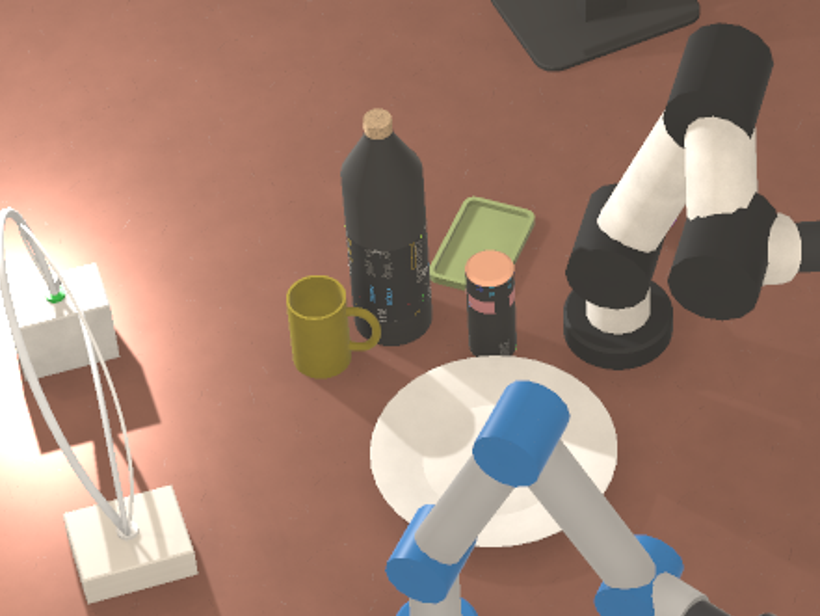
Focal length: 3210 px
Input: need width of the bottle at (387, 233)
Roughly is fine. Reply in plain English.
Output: Width-wise, the bottle at (387, 233) comes in at 8 cm.
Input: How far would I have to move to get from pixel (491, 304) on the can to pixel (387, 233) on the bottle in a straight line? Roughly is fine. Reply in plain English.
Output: Taking depth into account, pixel (491, 304) on the can and pixel (387, 233) on the bottle are 14 cm apart.
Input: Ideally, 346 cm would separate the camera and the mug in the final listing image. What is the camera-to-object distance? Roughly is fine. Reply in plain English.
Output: The mug has a depth from the camera of 348 cm.
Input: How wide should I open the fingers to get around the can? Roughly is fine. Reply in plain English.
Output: Width-wise, the can comes in at 5 cm.
